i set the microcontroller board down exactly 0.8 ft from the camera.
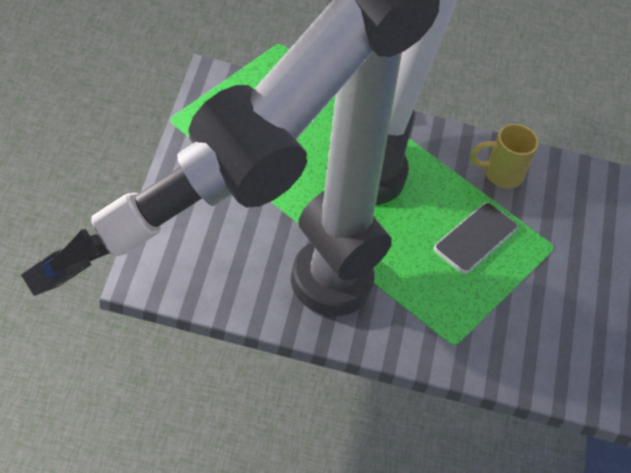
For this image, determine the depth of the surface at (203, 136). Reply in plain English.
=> Looks like 4.8 ft.
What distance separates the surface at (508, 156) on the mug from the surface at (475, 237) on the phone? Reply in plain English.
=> roughly 0.5 ft
